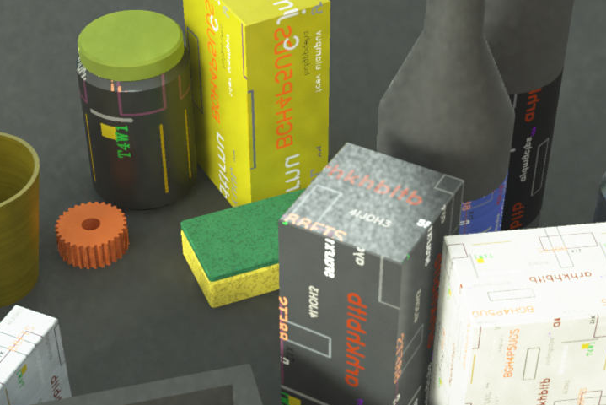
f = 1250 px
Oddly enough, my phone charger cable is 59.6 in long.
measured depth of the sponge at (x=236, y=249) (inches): 33.3
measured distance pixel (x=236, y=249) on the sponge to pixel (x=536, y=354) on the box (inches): 11.7
